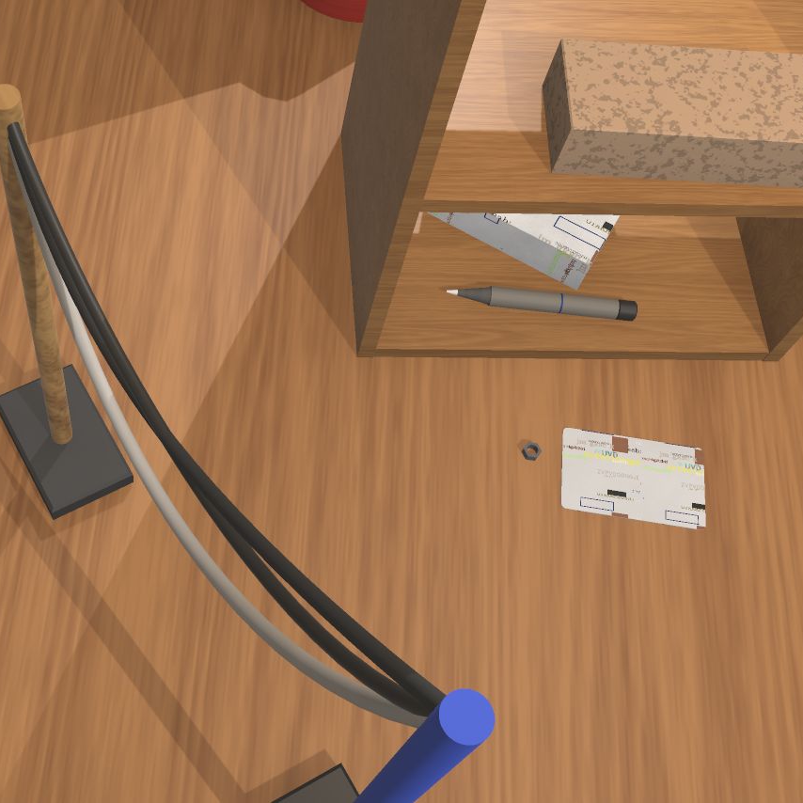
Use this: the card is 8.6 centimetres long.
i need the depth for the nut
73.7 centimetres.
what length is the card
8.6 centimetres.
